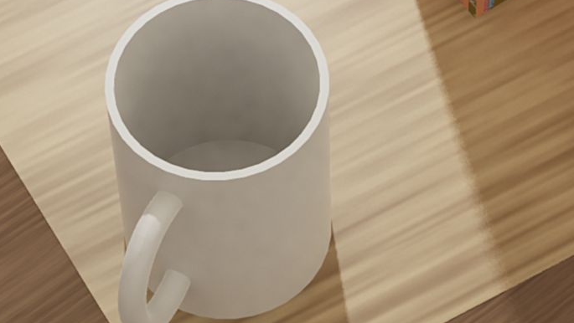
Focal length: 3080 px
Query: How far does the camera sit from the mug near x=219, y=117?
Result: 115.2 cm or so.
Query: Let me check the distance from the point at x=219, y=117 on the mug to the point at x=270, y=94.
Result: Looks like 3 cm.
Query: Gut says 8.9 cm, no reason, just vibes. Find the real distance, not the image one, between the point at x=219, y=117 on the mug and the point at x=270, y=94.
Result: Somewhere around 3 cm.
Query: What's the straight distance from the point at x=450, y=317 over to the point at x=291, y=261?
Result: My estimate is 6.5 cm.
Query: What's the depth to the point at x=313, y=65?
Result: It's roughly 107.7 cm from the lens.
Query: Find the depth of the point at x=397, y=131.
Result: Estimated at 117.1 cm.
